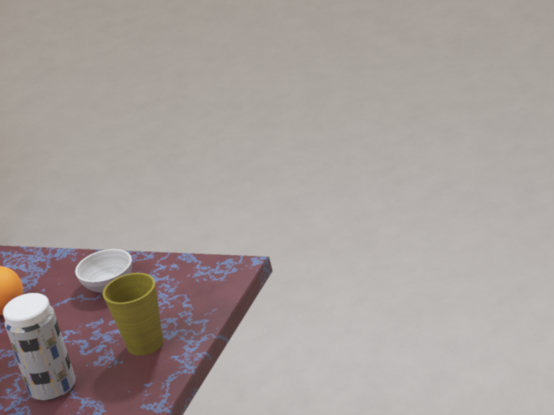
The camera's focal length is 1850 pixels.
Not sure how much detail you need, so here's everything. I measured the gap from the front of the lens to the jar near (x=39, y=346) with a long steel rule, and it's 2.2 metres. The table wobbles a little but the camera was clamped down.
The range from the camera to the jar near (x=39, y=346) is 2.2 metres.
